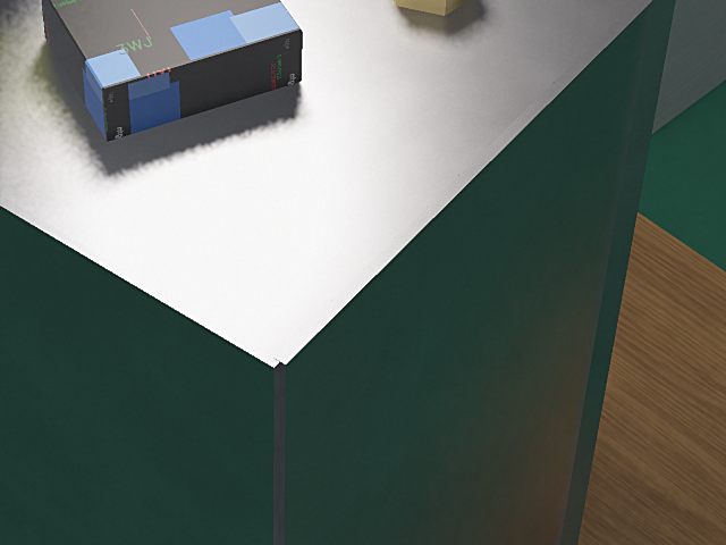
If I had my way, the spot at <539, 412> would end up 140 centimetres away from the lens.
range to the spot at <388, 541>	99.2 centimetres
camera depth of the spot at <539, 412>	109.6 centimetres
